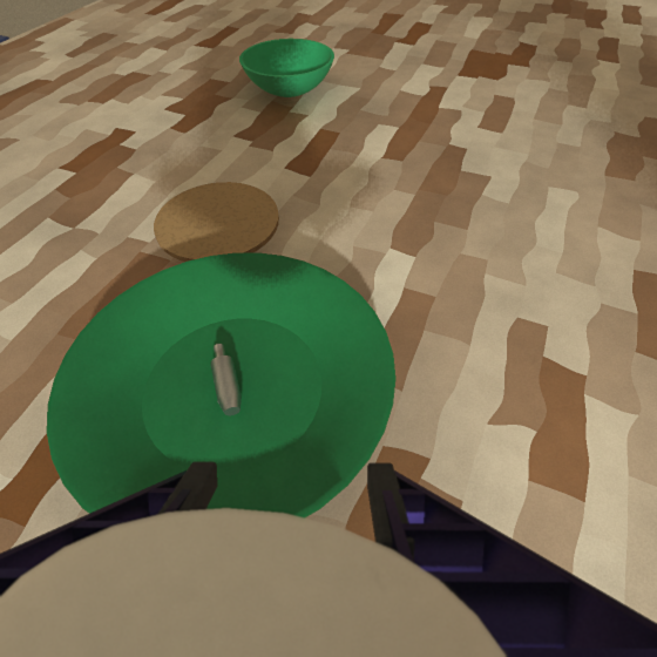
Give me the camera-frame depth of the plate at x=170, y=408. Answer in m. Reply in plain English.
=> 0.219 metres or so.
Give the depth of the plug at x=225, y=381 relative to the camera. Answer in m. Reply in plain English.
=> Roughly 0.214 metres from the viewpoint.
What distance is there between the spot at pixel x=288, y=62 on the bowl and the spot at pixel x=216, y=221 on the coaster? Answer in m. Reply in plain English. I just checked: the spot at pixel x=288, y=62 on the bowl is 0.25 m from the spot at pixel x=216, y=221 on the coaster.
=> You said it's 0.25 metres.
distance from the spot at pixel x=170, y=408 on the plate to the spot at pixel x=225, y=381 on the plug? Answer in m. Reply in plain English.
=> It comes to 0.031 metres.
